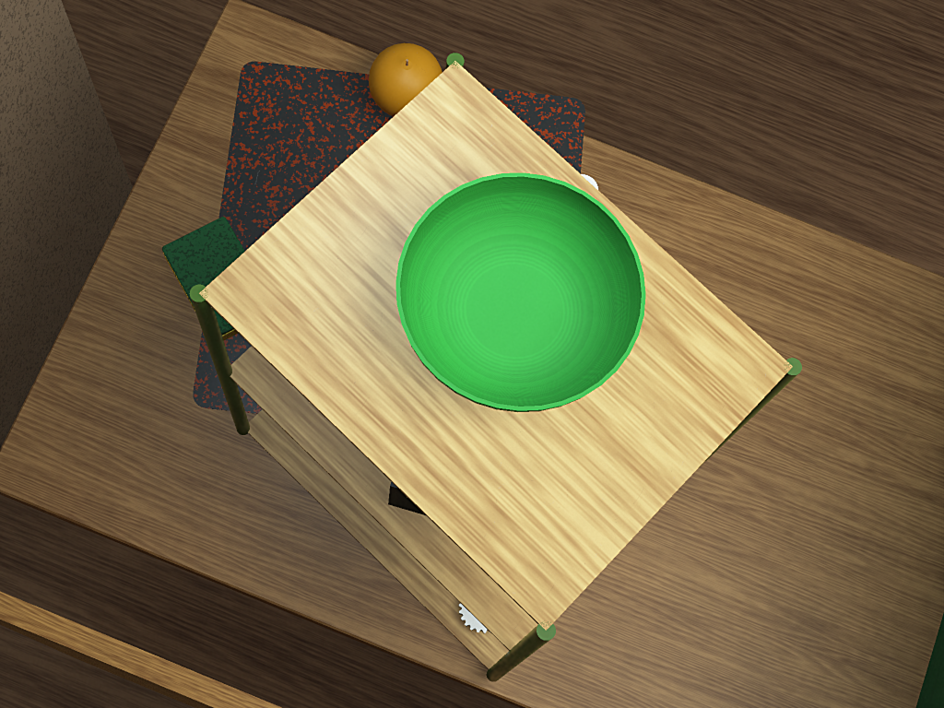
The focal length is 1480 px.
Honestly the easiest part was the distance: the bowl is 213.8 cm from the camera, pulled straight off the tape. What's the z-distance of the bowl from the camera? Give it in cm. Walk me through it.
Depth = 213.8 cm (as stated)
There's nothing to calculate: the depth is 213.8 cm.
